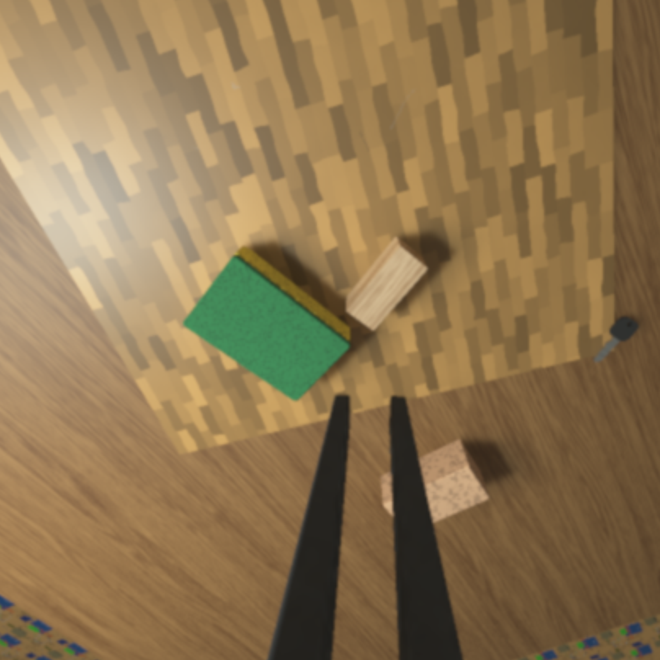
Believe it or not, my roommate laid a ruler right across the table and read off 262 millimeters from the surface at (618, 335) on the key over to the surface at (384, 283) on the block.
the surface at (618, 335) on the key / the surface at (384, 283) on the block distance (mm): 262
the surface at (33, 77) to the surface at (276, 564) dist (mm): 610
